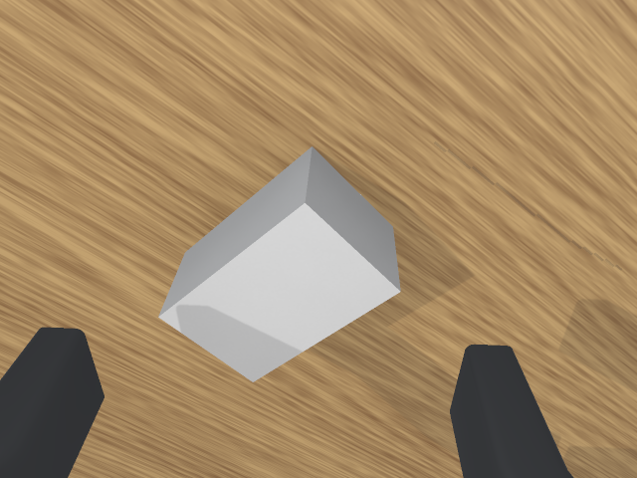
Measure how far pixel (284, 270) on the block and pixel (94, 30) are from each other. 0.071 meters
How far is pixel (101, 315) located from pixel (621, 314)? 0.167 meters
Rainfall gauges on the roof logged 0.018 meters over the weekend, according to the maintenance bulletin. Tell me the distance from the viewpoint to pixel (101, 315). 0.176 meters
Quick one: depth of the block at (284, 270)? 0.125 meters
